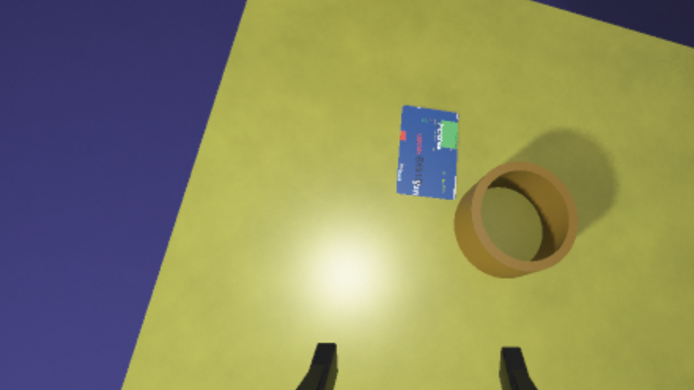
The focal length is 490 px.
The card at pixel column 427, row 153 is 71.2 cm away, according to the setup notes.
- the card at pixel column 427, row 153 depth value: 71.2 cm.
